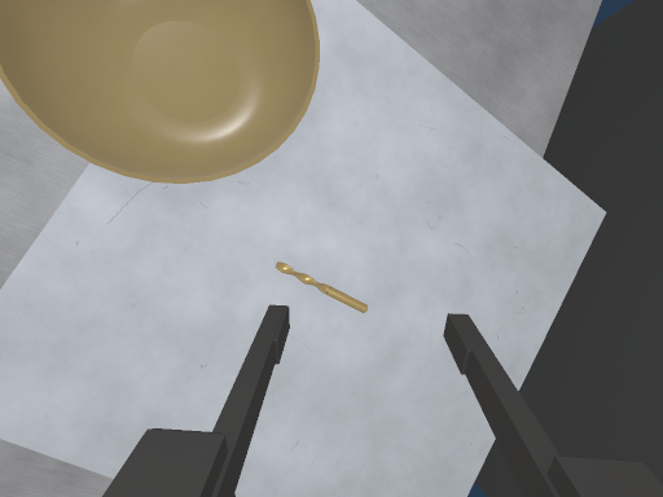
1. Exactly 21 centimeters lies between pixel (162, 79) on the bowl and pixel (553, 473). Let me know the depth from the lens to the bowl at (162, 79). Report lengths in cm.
15.8
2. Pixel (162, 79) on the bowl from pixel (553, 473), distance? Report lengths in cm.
21
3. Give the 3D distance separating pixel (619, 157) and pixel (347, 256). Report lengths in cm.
51.7
